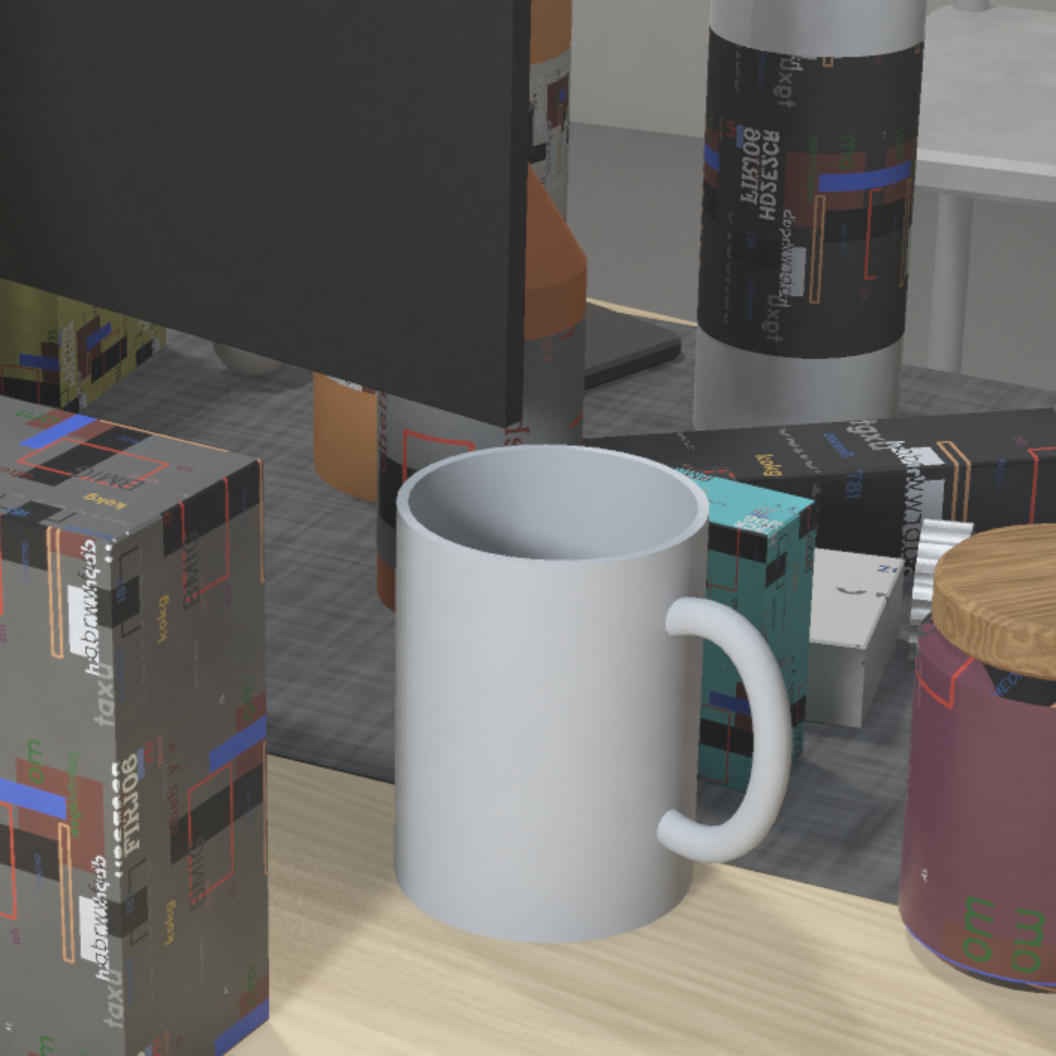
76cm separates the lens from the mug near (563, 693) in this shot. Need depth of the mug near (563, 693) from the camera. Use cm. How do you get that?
Depth ≈ 76.0 cm (given)
So the depth is 76.0 cm.
